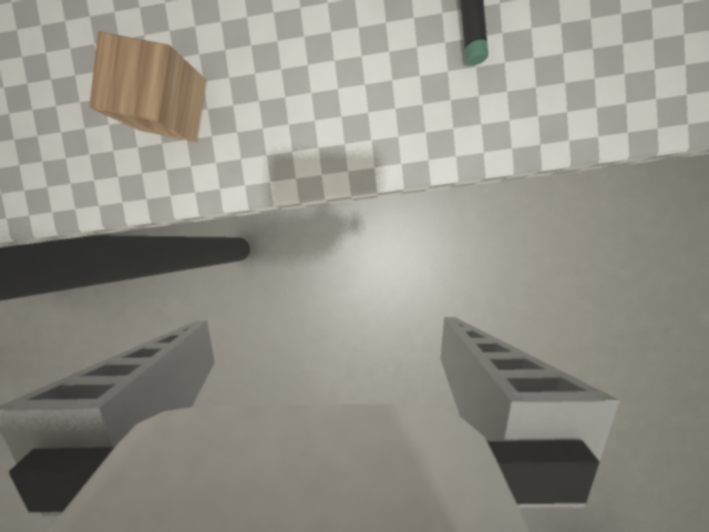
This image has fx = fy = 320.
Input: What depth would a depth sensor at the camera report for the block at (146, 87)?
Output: approximately 0.187 m
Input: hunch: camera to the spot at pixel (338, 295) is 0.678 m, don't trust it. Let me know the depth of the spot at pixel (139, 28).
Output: approximately 0.228 m
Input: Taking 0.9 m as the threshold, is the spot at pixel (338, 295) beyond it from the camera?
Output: yes
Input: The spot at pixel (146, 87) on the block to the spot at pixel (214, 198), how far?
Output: approximately 0.075 m
